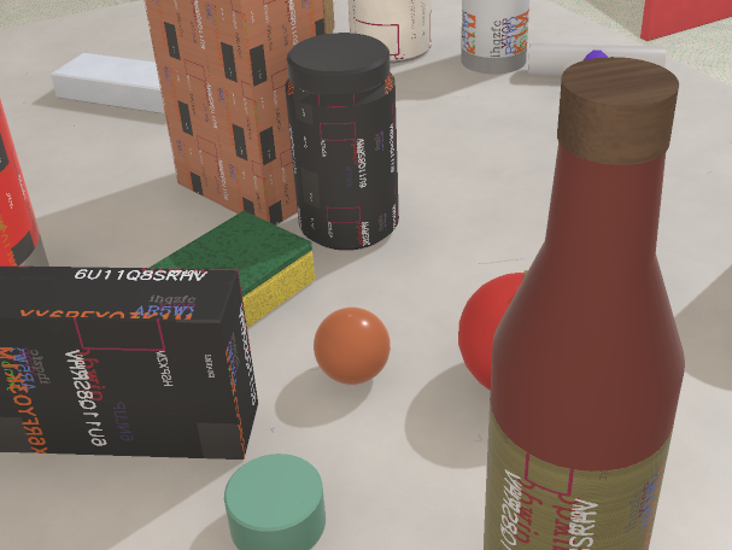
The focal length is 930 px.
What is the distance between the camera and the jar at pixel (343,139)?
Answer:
0.532 meters.
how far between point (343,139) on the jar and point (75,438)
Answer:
0.217 meters.
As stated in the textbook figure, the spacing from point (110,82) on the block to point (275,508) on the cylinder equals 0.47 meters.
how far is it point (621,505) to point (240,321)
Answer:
0.203 meters.
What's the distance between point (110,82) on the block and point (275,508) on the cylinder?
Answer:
0.47 meters.
